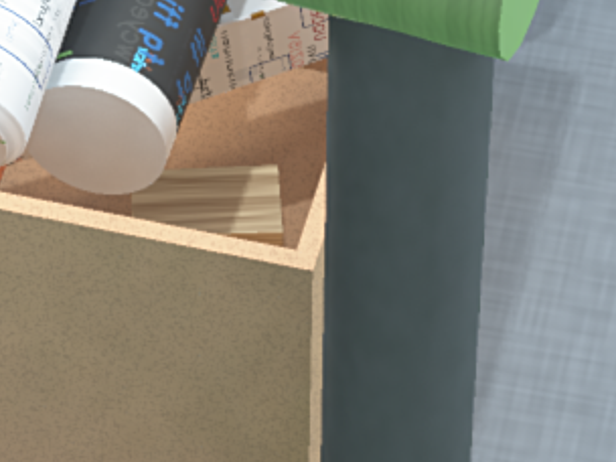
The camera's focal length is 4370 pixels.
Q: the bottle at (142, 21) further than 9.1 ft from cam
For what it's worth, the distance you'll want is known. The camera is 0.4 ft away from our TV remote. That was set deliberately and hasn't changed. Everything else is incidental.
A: no
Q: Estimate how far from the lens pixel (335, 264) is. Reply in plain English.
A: Somewhere near 4.6 ft.
